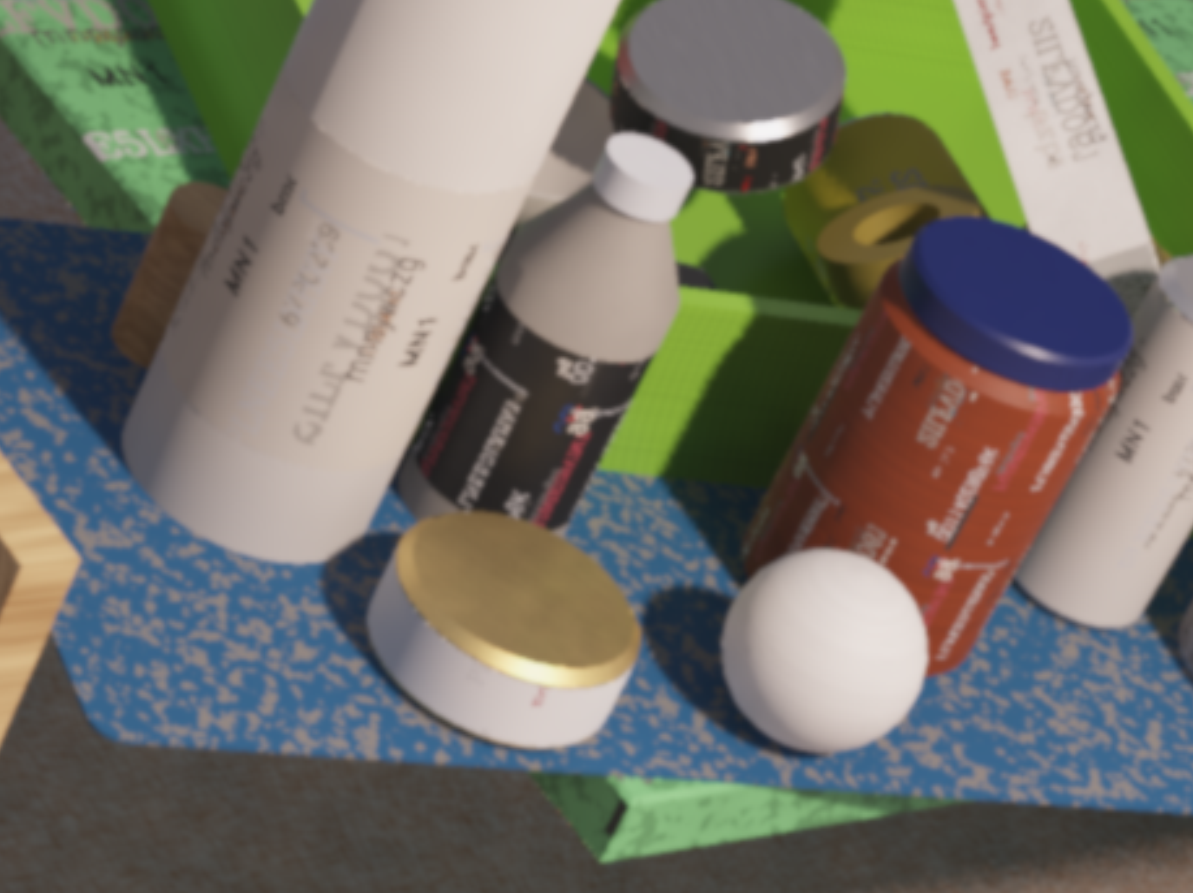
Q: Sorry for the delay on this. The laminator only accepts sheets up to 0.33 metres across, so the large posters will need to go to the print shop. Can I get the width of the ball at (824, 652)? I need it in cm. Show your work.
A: Distance ~ 172.6 cm
Endpoints: (753, 579), (897, 723)
Apparent size = sqrt((897 - 753)**2 + (723 - 579)**2) = 204 px
Focal length ~ 5290 px
Physical size = distance * apparent size / focal length = 172.6 * 204 / 5290 = 6.7 cm
